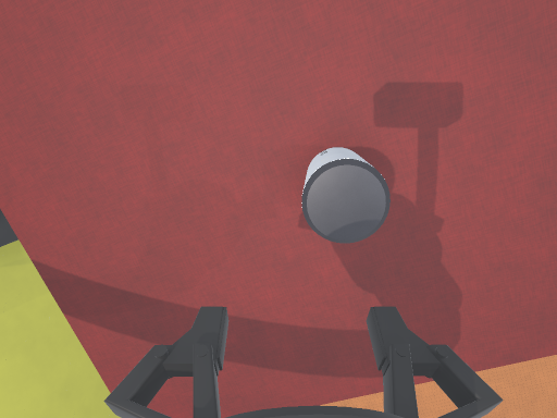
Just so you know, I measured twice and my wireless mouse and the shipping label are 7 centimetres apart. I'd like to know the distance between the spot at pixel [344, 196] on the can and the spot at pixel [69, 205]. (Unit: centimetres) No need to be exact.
approx. 36 centimetres
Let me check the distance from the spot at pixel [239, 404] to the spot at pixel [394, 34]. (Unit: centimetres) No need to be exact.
approx. 50 centimetres
